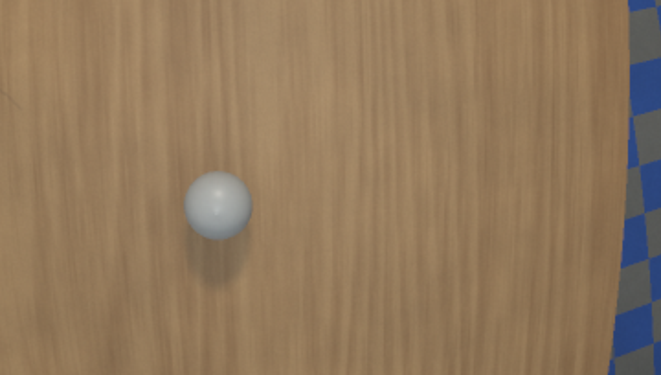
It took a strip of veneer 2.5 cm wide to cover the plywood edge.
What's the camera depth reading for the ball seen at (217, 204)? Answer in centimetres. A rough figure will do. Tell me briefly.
In camera coordinates, the ball seen at (217, 204) has a depth of 23 cm.
